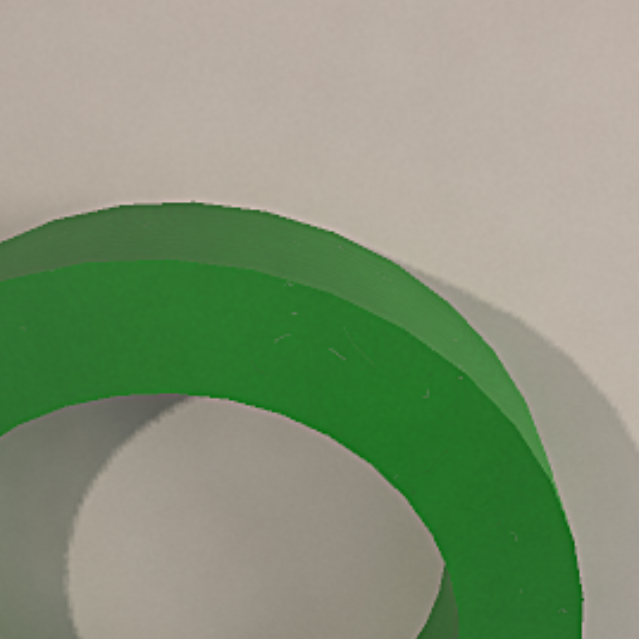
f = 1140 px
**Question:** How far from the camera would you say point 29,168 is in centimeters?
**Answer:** 15.5

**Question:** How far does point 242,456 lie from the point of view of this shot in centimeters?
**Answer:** 17

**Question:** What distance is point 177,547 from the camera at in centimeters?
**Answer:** 17.6

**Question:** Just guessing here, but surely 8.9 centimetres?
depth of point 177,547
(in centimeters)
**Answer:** 17.6

